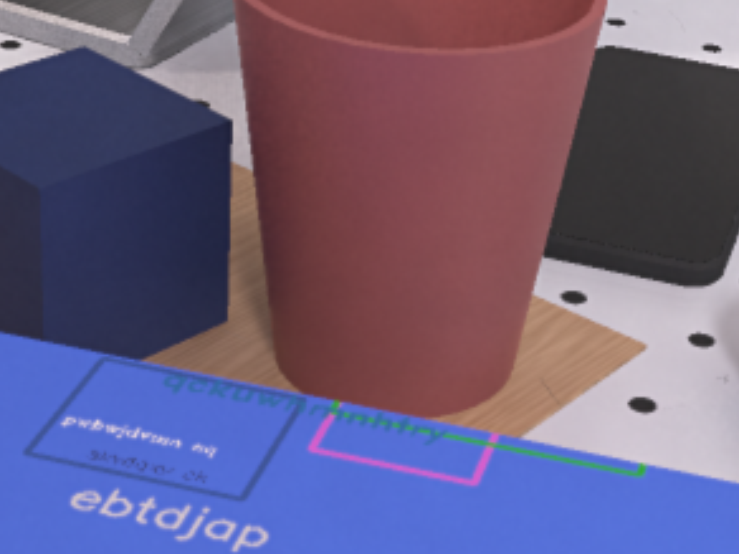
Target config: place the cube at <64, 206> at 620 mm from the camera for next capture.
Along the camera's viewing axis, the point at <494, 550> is 349 mm out.
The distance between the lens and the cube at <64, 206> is 462 mm.
